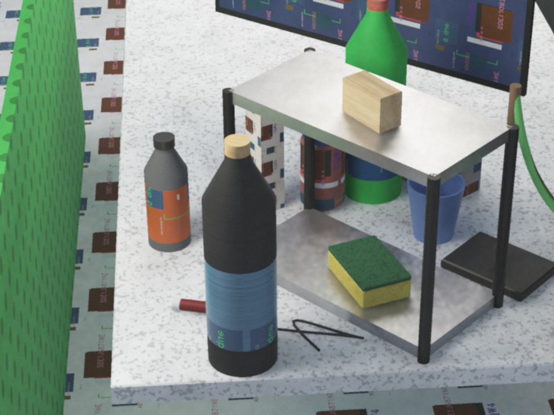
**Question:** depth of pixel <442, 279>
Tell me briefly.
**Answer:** Estimated at 1.91 m.

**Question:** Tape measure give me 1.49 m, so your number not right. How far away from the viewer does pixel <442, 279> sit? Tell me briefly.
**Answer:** Using the given value, 1.49 m.

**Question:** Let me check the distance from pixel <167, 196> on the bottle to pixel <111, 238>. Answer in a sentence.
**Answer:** It comes to 0.95 m.

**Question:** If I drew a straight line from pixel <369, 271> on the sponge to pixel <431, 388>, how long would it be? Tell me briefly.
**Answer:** Straight line: 0.69 m.

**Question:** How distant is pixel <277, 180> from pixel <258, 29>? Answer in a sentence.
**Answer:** I get 0.49 m.

